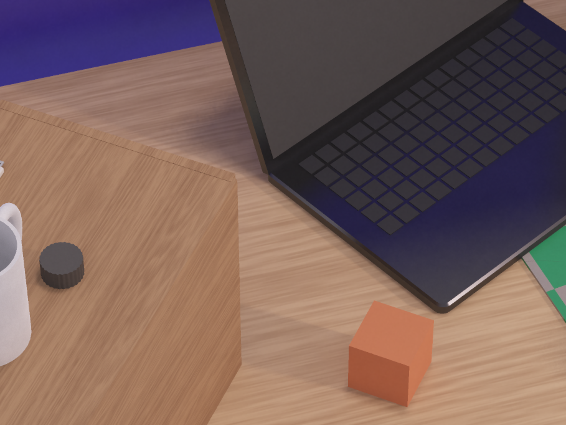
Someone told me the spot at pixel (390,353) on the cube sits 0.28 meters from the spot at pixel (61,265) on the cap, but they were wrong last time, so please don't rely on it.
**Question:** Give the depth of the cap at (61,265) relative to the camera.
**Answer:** Relative to the camera, the cap at (61,265) sits at a depth of 1.89 meters.

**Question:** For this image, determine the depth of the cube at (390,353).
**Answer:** The distance from the camera to the cube at (390,353) is 2.07 meters.

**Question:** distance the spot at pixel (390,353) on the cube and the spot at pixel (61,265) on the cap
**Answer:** Measured point to point, the spot at pixel (390,353) on the cube and the spot at pixel (61,265) on the cap are 0.31 meters apart.

